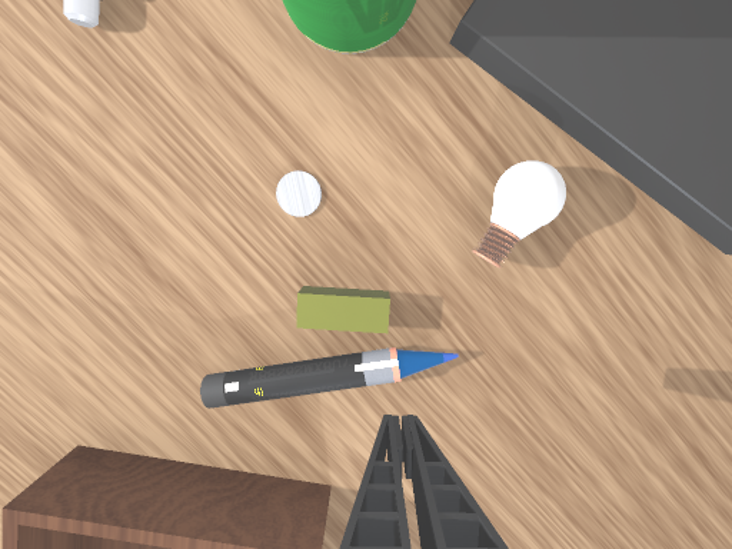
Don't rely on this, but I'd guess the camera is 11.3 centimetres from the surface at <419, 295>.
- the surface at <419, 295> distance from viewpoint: 22.3 centimetres
